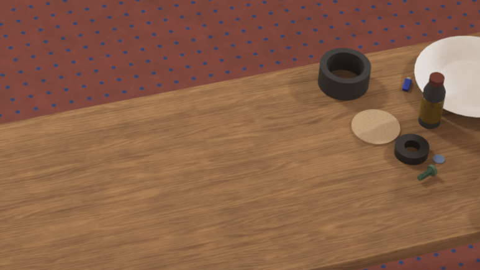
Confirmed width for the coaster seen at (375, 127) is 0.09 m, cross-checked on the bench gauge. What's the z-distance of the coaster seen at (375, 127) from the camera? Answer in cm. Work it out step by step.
Physical size ≈ 9.0 cm (from the question)
Edges: (351, 127), (399, 127)
Apparent size = 399 − 351 = 48 px
Focal length ≈ 2270 px
Distance from the camera = focal length × physical size / apparent size = 2270 × 9.0 / 48 = 425.6 cm
